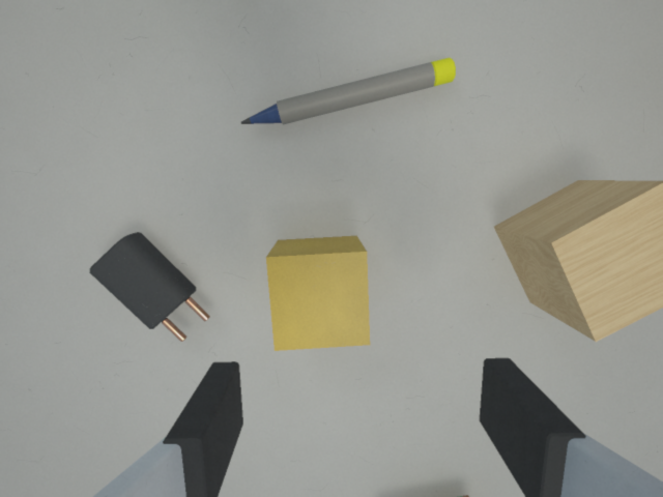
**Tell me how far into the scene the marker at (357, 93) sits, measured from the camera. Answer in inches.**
7.4 in

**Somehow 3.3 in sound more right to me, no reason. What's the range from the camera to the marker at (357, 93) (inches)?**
7.4 in

